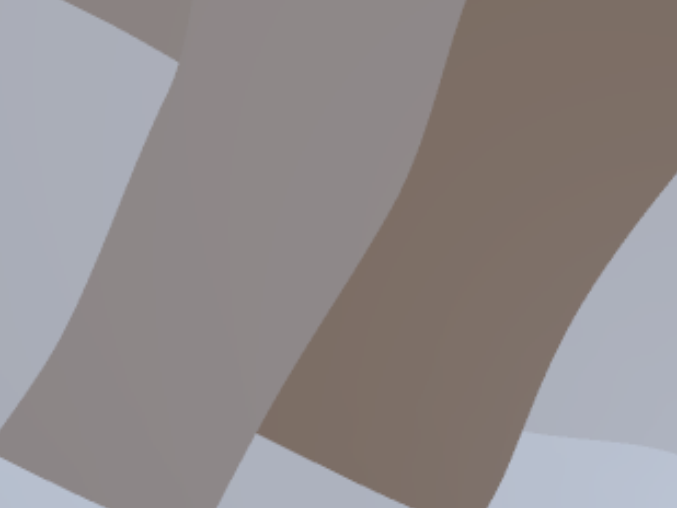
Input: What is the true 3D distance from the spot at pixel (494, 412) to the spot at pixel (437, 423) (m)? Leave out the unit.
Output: 0.005
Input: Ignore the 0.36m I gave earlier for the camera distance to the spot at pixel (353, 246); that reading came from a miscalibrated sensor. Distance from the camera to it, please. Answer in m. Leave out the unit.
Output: 0.099
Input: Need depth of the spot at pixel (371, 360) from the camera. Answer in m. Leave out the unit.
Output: 0.102
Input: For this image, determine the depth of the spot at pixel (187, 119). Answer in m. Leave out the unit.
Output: 0.095
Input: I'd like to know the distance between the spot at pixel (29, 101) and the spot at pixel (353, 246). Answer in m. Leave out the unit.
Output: 0.026
